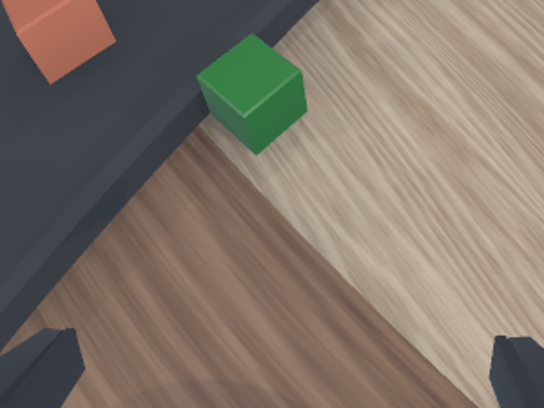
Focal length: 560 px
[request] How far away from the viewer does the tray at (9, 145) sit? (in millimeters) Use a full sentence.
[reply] The scene depth at the tray at (9, 145) is 201mm.
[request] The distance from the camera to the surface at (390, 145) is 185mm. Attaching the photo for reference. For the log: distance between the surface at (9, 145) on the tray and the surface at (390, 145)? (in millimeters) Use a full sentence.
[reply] The vector from the surface at (9, 145) on the tray to the surface at (390, 145) has a length of 144mm.
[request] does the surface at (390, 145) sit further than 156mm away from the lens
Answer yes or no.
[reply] yes
